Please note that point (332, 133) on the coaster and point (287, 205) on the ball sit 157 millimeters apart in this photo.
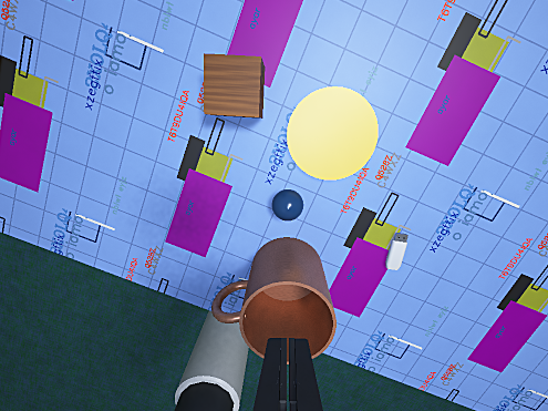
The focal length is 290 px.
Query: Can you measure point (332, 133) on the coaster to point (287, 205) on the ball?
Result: 157 millimeters
